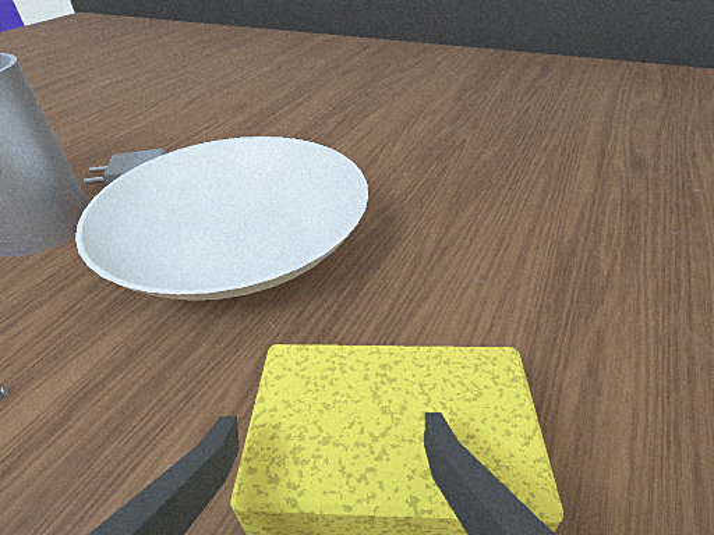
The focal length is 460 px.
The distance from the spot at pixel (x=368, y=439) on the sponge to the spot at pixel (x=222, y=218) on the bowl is 21.3 centimeters.
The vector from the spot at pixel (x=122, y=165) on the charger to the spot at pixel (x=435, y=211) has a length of 25.2 centimeters.
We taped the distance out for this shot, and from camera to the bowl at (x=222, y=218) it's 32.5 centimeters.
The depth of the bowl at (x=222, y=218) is 32.5 centimeters.
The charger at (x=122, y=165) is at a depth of 36.8 centimeters.
